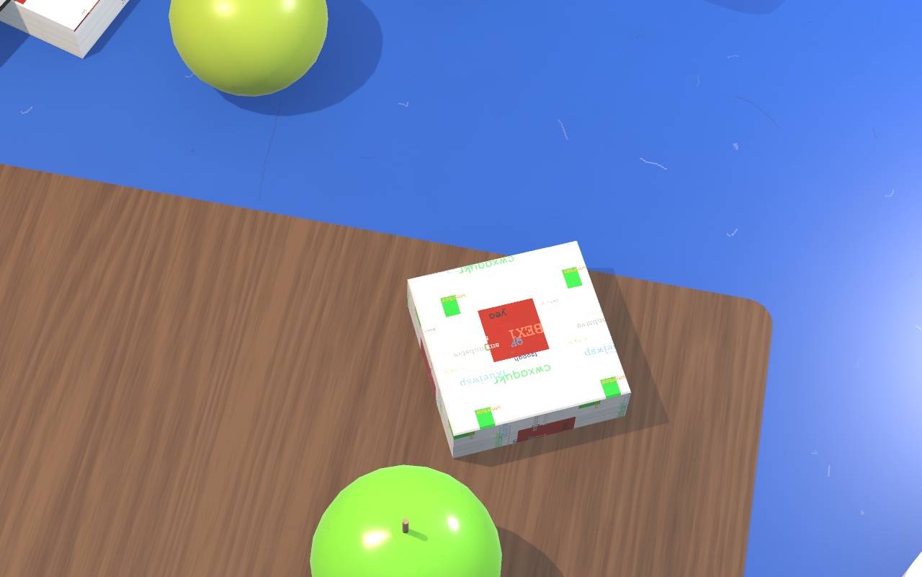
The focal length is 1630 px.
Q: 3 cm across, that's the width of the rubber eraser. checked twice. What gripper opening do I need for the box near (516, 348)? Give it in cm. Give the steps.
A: Distance ≈ 73.0 cm
Opposite edges: (427, 369), (606, 325)
Span in the image = sqrt((606 - 427)^2 + (369 - 325)^2) = 184 px
Actual span = distance * span in the image / focal length = 73.0 * 184 / 1630 = 8.2 cm
